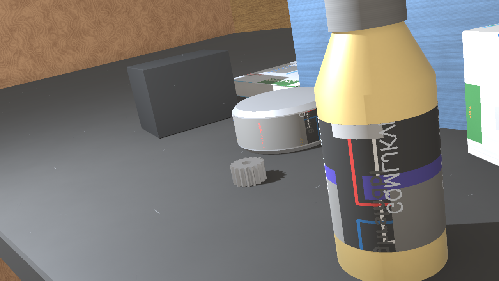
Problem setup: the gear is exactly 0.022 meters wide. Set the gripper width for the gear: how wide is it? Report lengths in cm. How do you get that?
True size ≈ 2.2 cm (given)
No estimate is needed, so the answer is 2.2 cm.
